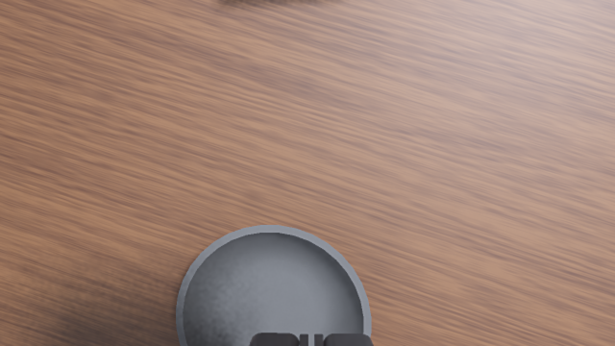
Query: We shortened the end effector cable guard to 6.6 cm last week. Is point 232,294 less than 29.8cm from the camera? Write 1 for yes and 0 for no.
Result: 1
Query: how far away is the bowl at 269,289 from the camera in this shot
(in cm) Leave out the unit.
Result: 24
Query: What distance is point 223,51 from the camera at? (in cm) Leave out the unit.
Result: 23.5
